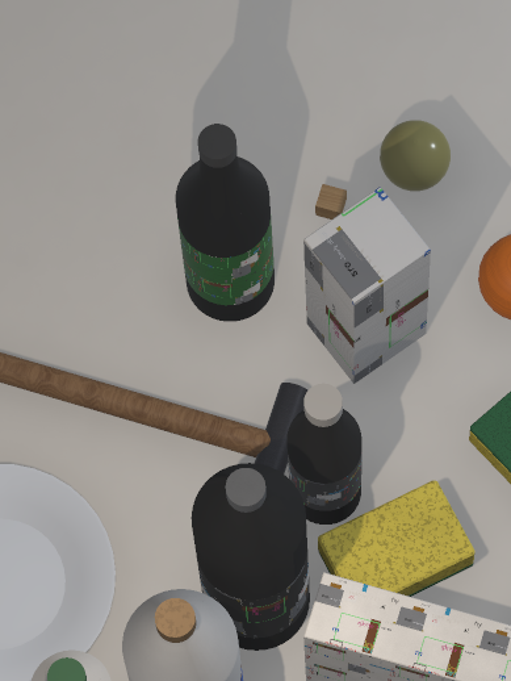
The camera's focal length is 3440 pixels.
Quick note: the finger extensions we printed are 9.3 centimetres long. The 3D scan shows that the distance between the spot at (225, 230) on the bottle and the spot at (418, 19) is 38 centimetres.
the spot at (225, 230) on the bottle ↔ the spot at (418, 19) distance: 38 centimetres.
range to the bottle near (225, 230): 278 centimetres.
